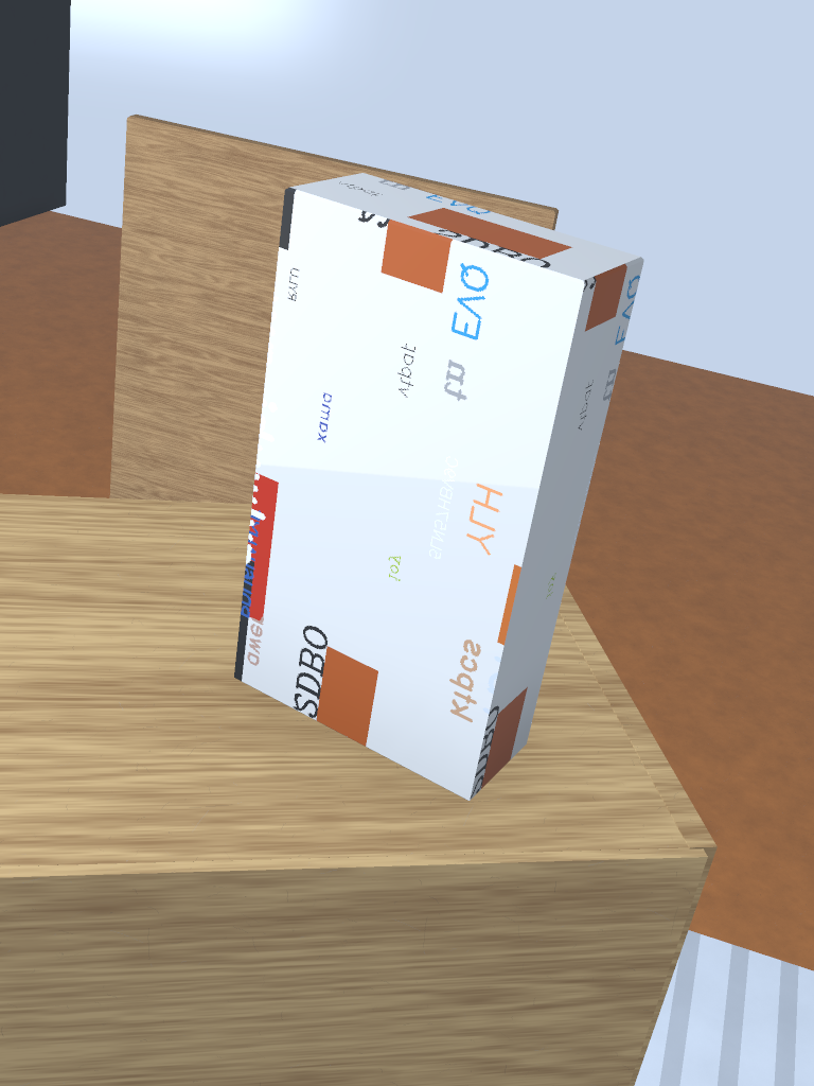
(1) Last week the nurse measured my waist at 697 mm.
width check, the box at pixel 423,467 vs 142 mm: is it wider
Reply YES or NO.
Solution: NO.
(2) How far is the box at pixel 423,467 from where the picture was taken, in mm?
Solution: 351
